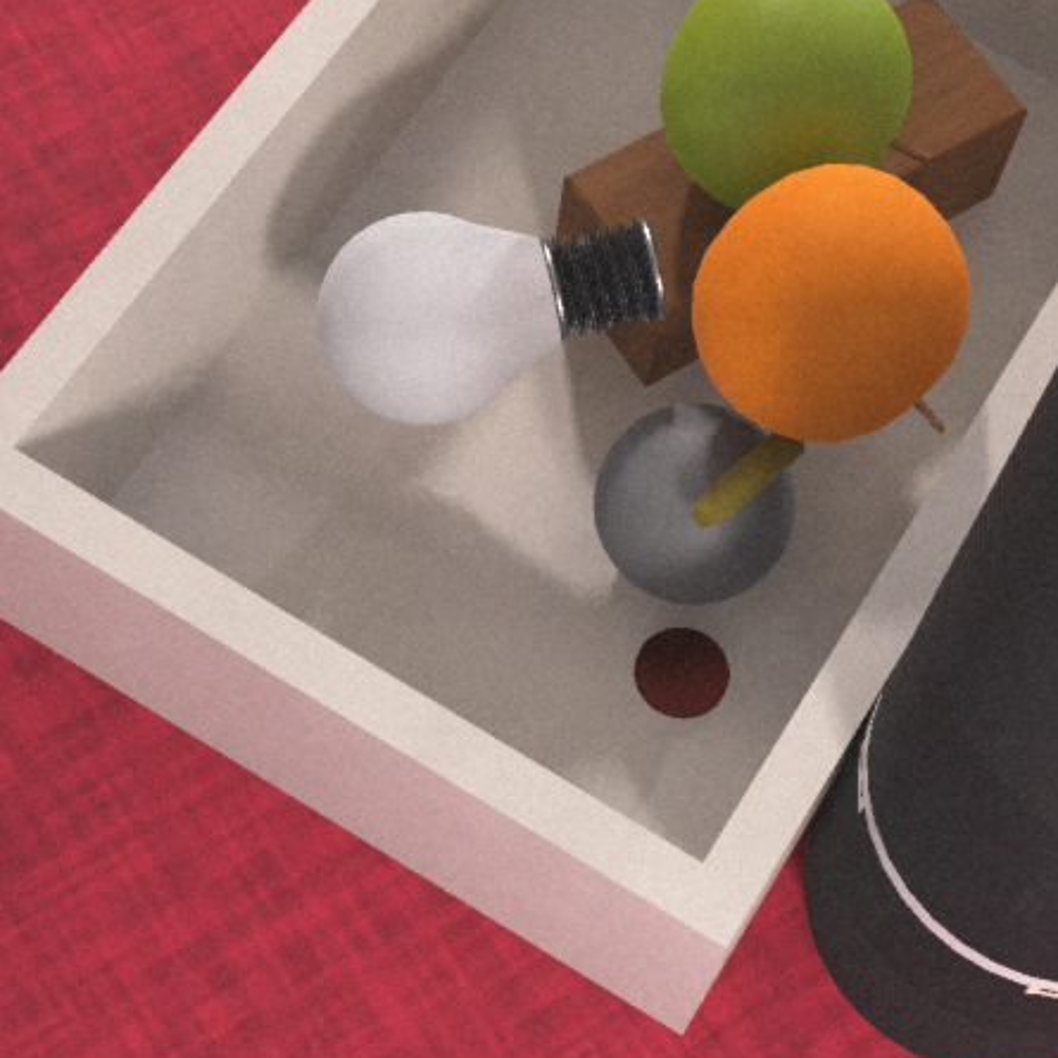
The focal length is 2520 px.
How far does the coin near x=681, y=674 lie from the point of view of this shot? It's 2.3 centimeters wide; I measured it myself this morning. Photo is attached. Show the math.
Real span = 2.3 cm (from the question)
Edge pixels: (635, 672), (728, 672)
Span in pixels = 728 - 635 = 93 px
Depth = focal length × real span / span in pixels = 2520 × 2.3 / 93 = 62.3 cm
